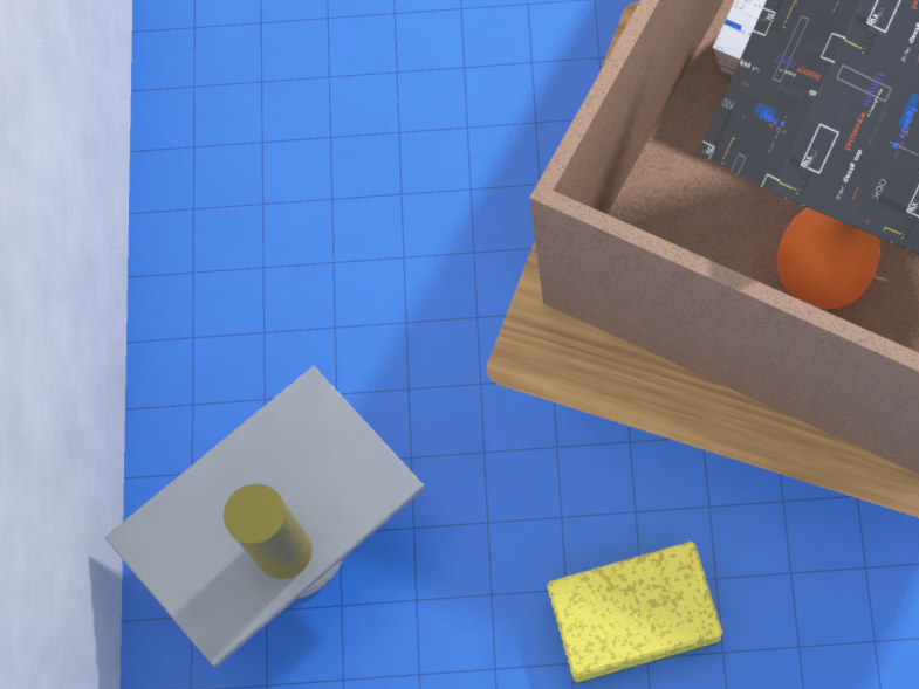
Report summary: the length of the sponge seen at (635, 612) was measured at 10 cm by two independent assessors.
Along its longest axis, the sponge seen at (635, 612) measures 10 cm.
